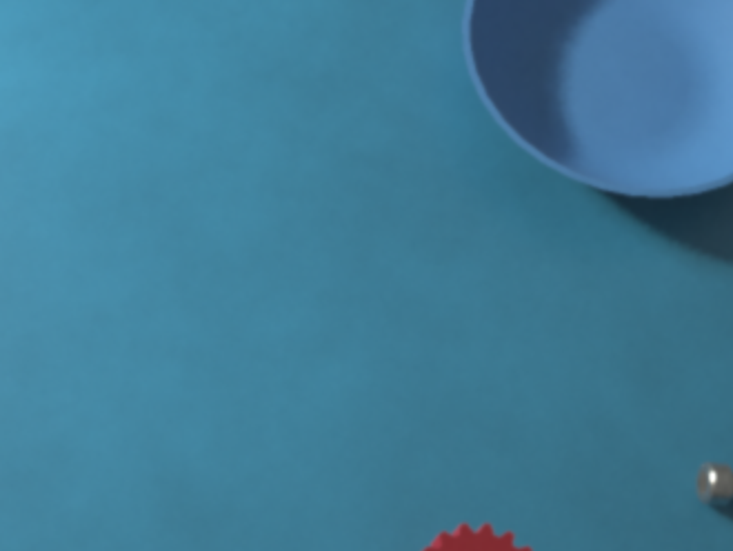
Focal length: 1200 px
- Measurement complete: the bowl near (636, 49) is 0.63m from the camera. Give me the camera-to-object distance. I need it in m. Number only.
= 0.63
